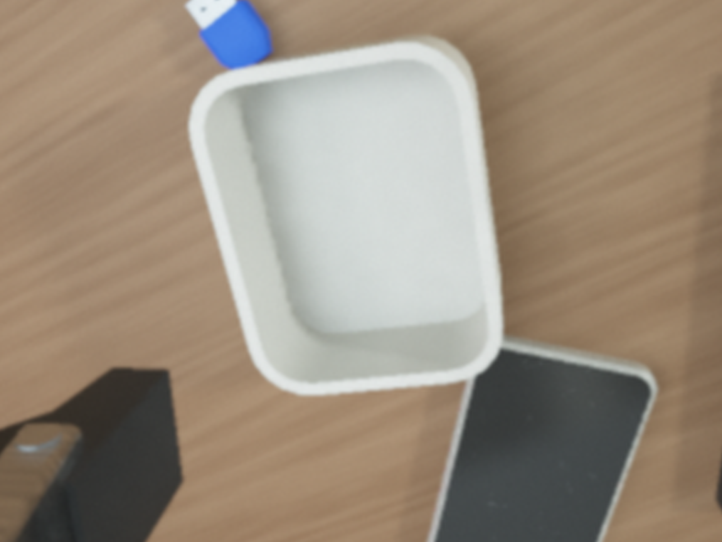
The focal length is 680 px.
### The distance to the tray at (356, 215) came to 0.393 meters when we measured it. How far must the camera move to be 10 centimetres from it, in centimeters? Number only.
29.3

